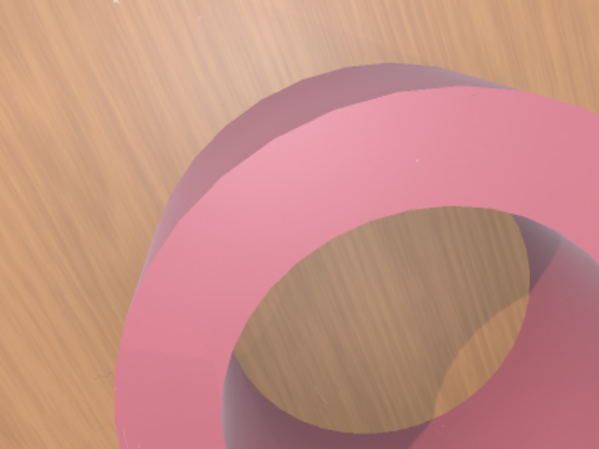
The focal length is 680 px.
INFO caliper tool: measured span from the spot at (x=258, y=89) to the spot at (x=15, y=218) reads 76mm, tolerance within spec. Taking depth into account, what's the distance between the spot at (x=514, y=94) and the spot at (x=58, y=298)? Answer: About 136mm.
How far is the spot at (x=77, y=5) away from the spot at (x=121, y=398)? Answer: About 99mm.
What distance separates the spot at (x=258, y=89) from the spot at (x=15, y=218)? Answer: 76mm.
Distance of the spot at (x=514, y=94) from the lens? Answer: About 131mm.
